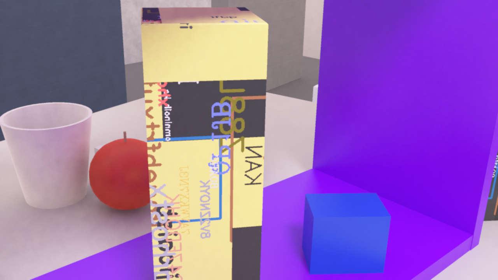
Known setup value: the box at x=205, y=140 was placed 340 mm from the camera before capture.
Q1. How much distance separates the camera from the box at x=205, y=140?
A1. 340 mm

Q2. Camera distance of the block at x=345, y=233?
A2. 445 mm

